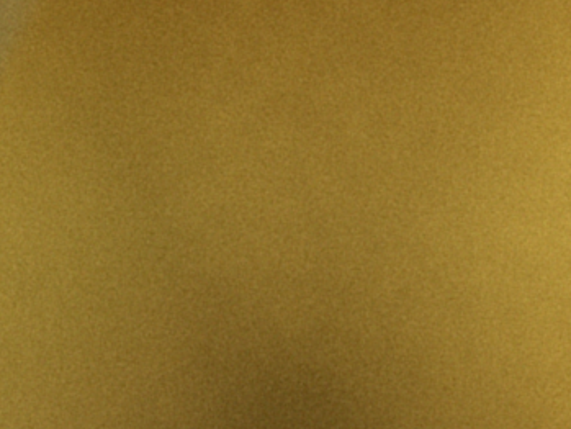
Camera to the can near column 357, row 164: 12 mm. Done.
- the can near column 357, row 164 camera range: 12 mm
